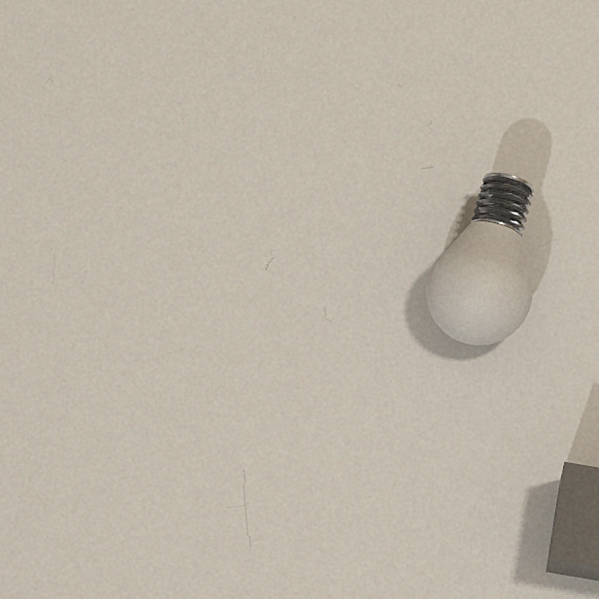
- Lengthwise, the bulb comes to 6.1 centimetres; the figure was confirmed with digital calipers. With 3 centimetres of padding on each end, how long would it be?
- 12.1 centimetres
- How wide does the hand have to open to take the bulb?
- about 3.4 centimetres
